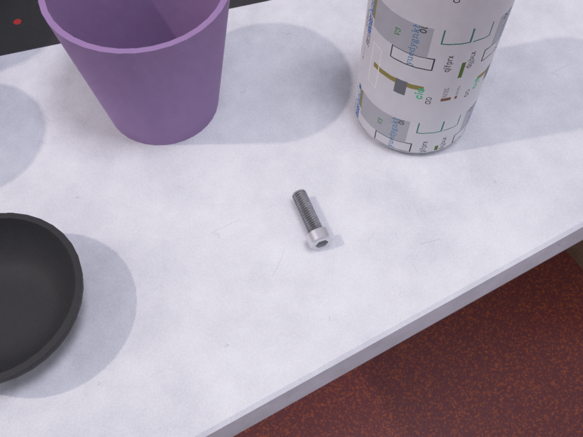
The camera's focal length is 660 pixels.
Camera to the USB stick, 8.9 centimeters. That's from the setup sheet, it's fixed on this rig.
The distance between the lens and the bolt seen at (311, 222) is 33.4 centimeters.
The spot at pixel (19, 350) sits 30.4 centimeters from the camera.
